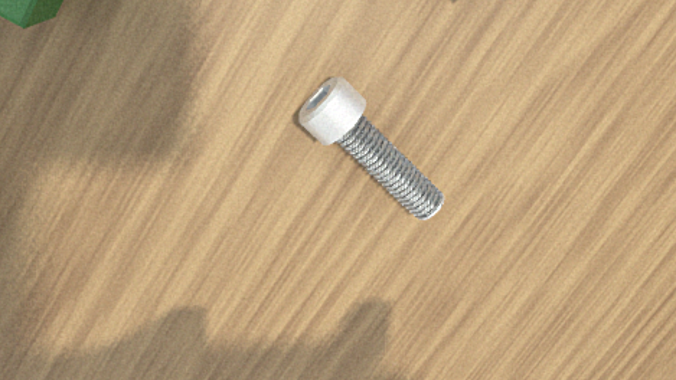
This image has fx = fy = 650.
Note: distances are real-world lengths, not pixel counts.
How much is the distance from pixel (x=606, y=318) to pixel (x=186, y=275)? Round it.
Close to 13 centimeters.
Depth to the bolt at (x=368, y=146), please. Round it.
Its depth is about 16 centimeters.
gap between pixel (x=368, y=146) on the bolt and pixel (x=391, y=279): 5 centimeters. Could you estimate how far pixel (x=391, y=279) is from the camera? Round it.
20 centimeters.
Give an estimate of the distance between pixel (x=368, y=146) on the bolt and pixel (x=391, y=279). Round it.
It comes to 5 centimeters.
